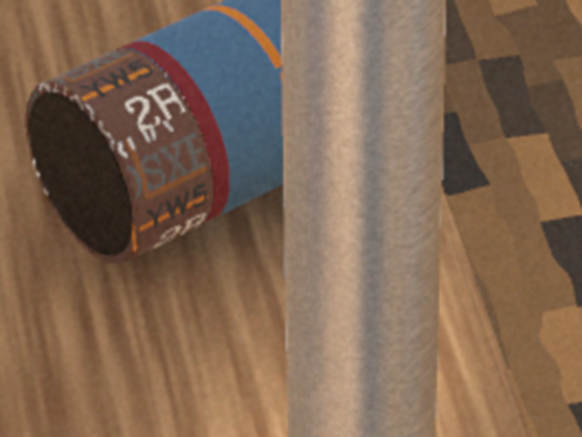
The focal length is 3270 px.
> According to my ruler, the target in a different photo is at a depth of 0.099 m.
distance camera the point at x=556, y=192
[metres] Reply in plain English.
I'd say 1.432 m.
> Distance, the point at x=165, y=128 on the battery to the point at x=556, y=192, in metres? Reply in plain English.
The distance is about 1.019 m.
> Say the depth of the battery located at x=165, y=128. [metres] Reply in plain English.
It's 0.422 m away.
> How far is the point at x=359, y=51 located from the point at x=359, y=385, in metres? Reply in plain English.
Approximately 0.034 m.
